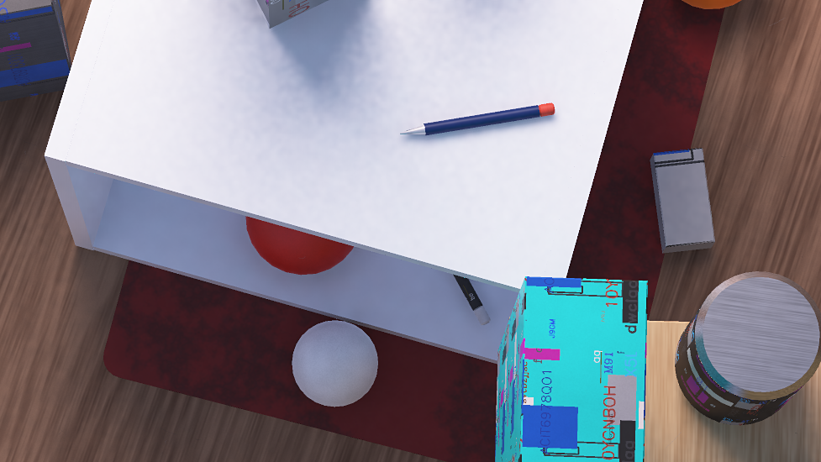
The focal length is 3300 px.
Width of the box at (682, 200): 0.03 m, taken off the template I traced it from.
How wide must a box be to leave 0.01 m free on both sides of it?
0.05 m

